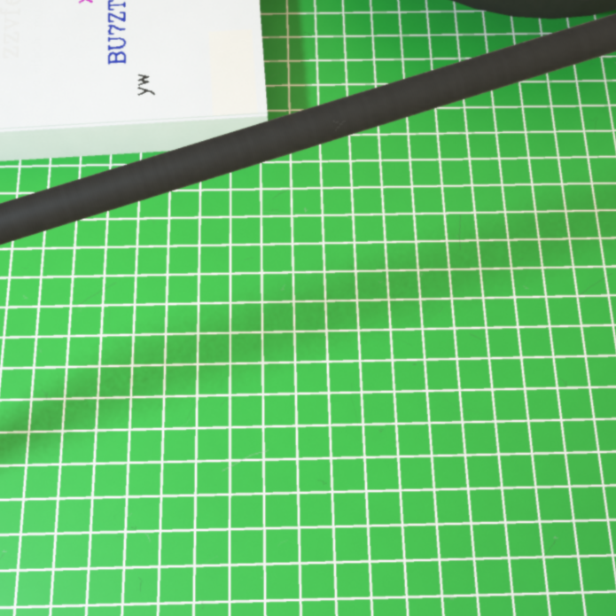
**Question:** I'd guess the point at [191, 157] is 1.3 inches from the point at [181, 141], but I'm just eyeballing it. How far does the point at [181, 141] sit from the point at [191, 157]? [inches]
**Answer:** 7.9 inches

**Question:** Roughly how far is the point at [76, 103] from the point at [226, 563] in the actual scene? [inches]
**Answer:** 7.1 inches

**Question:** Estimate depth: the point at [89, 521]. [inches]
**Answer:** 14.6 inches

